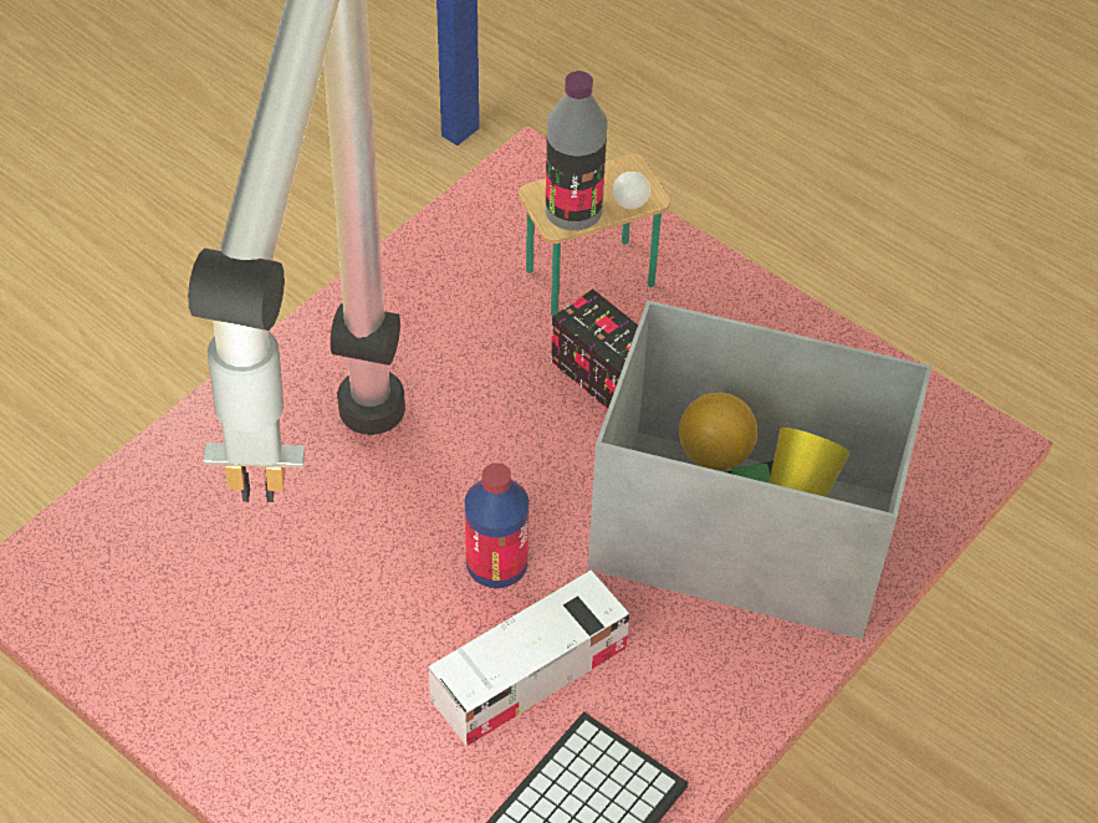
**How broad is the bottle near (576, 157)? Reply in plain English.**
The bottle near (576, 157): about 0.06 m.

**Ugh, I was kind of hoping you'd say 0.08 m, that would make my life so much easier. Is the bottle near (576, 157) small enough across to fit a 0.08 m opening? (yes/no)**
Yes

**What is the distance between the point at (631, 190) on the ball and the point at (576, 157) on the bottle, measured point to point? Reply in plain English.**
Around 0.1 m, point to point.

